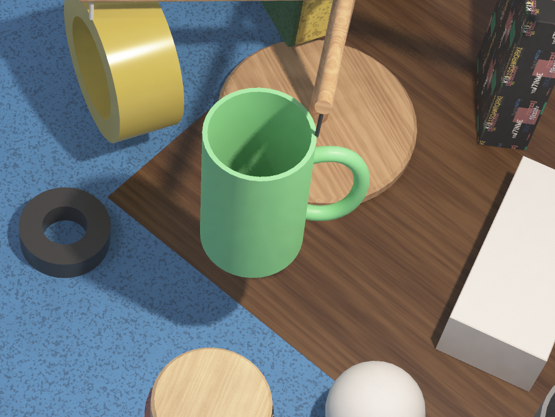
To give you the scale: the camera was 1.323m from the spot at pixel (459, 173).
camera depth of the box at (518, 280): 1.199m
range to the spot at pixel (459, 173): 1.323m
